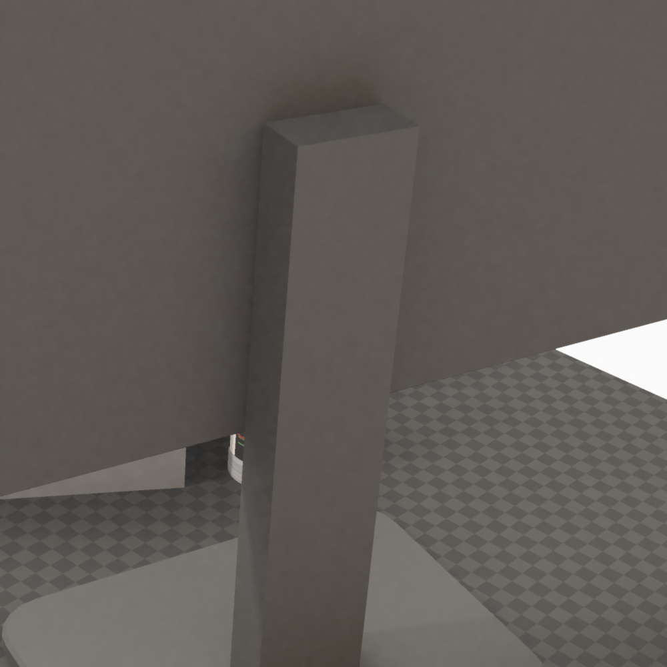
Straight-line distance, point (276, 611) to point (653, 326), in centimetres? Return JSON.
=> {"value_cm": 178.6}
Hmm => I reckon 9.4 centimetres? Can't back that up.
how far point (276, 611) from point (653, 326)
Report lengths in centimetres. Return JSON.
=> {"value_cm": 178.6}
